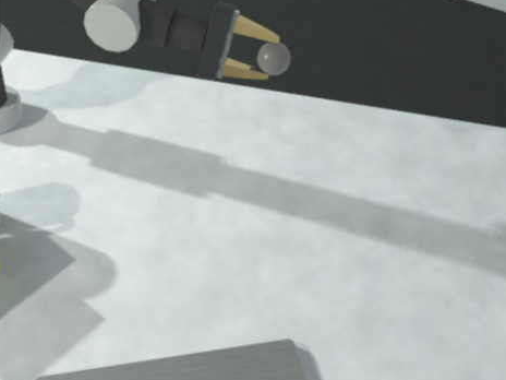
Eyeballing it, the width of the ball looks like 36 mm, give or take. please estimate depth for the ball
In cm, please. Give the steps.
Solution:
Real span ≈ 4.0 cm
Opposite edges: (257, 58), (289, 58)
Apparent span = 289 - 257 = 32 px
Focal length ≈ 760 px
Depth = focal length * real span / apparent span = 760 * 4.0 / 32 = 95.0 cm
